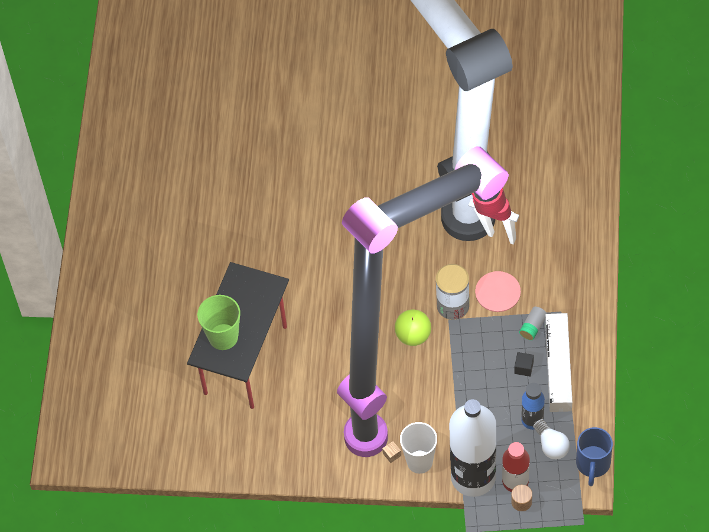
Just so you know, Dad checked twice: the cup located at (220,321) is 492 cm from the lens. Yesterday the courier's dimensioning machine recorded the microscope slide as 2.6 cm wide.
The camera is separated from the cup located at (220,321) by 492 cm.
